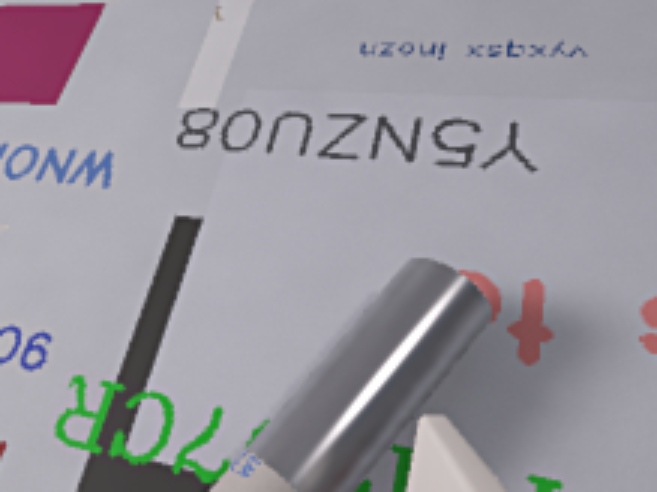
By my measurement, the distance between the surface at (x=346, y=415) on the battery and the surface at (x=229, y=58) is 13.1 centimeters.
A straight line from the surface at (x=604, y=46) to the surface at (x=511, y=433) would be 11.2 centimeters long.
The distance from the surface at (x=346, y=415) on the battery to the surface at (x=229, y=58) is 13.1 centimeters.
